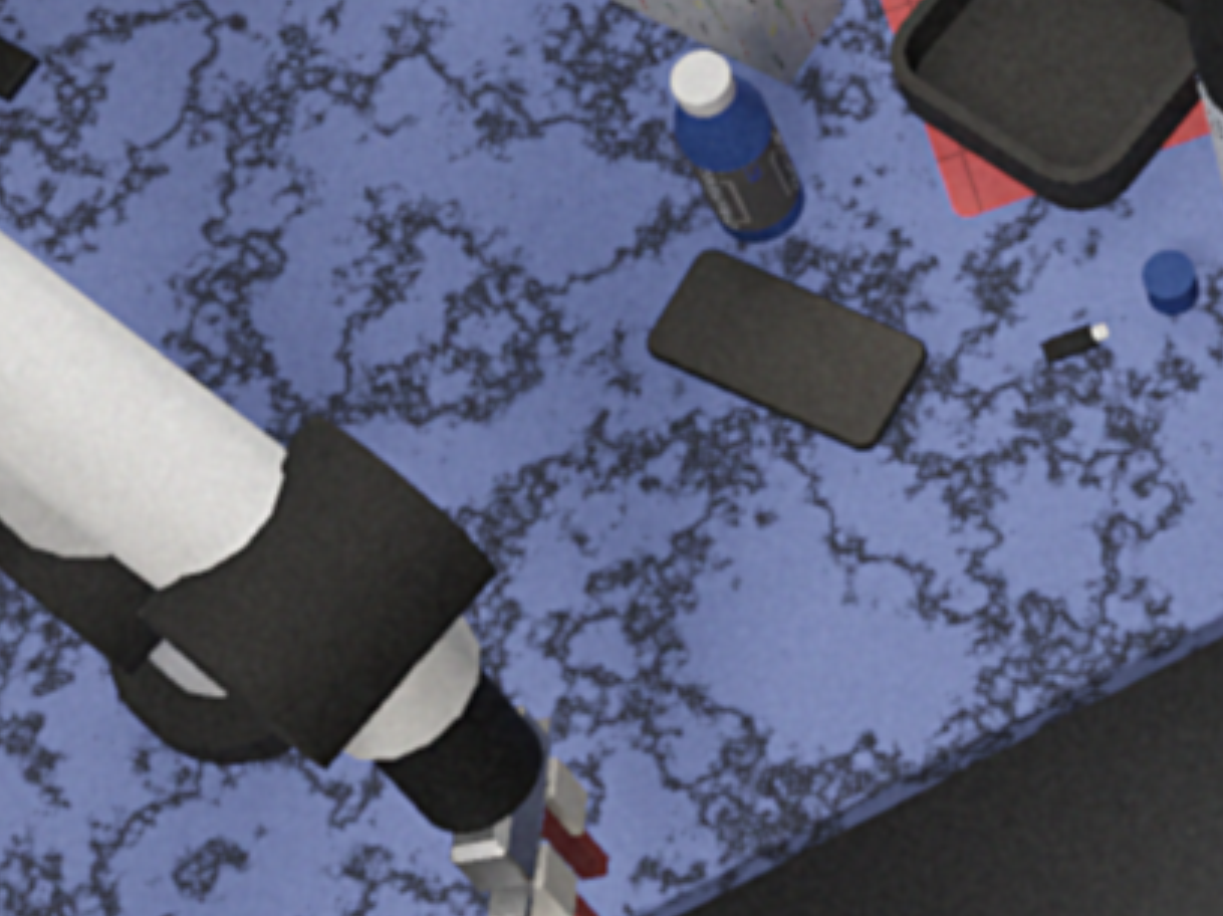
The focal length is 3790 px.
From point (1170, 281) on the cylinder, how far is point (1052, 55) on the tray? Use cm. approx. 16 cm
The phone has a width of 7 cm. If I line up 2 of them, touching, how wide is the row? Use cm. 14 cm
